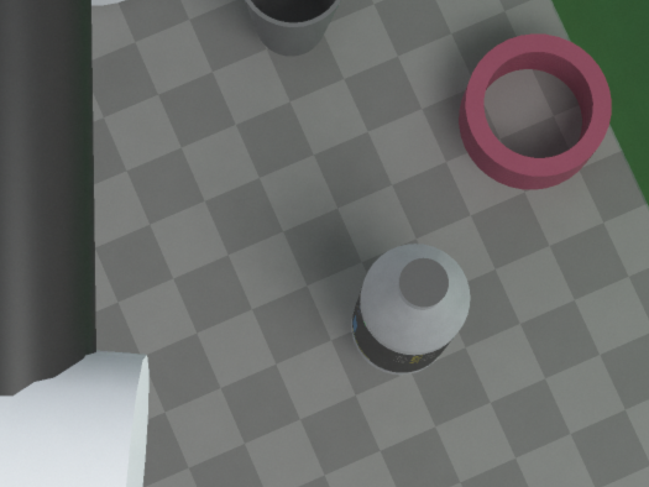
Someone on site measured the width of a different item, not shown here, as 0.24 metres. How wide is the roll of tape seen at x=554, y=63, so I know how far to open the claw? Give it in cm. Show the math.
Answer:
Depth: about 136.8 cm
Edge pixels: (469, 79), (599, 144)
Size in pixels = sqrt((599 - 469)^2 + (144 - 79)^2) = 145 px
Focal length: about 1970 px
Physical size = depth * size in pixels / focal length = 136.8 * 145 / 1970 = 10.1 cm
